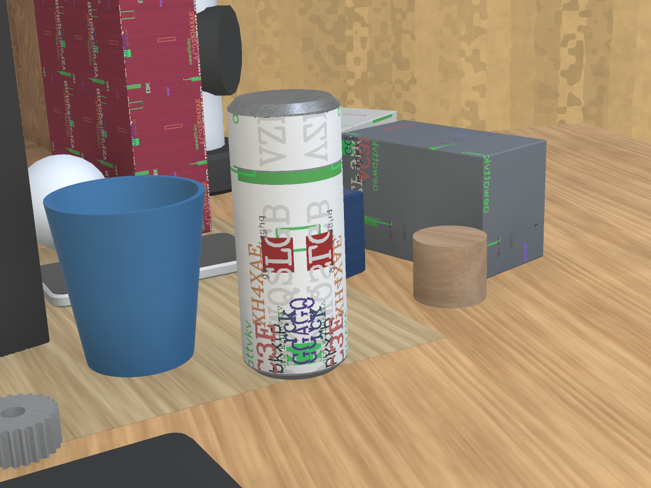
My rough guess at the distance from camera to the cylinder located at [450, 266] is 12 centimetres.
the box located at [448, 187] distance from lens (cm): 61
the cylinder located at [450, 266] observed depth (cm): 55.8
